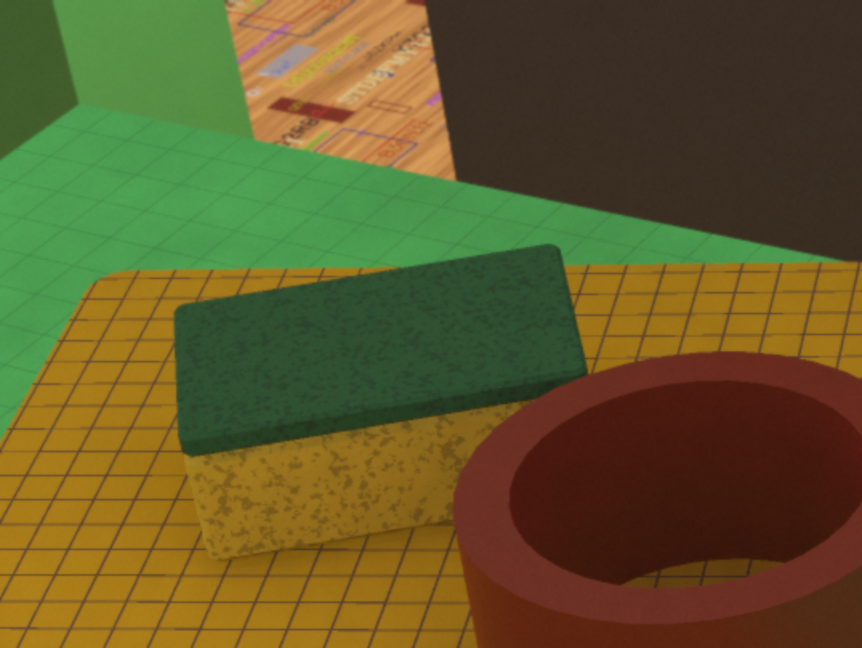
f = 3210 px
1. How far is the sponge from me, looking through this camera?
72.9 cm.
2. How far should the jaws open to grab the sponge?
9.3 cm.
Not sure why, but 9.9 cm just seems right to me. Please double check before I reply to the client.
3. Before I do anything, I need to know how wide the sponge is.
9.3 cm.
